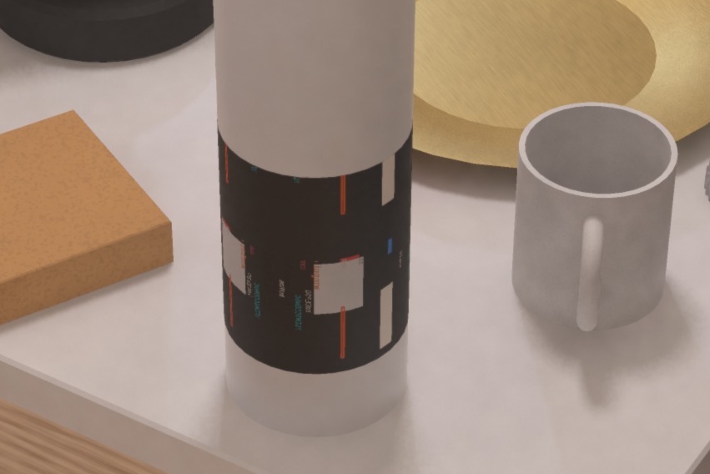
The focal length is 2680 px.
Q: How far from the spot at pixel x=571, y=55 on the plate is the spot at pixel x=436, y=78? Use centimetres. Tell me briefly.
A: Approximately 8 centimetres.
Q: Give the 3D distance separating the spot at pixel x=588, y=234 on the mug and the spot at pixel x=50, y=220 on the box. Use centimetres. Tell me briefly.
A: The distance is about 27.6 centimetres.
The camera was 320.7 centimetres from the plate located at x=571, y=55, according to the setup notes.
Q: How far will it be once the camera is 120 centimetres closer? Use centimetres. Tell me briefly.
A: Going by the figure you gave, it's 200.7 centimetres.
